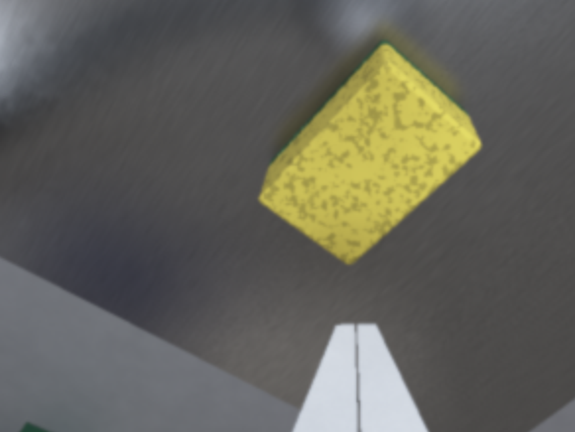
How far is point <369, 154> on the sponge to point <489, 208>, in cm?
around 9 cm
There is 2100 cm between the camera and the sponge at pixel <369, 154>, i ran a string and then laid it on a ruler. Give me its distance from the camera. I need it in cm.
Roughly 23.9 cm. The 2100 cm figure must have the wrong number or unit.
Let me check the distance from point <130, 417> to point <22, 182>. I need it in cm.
around 169.6 cm
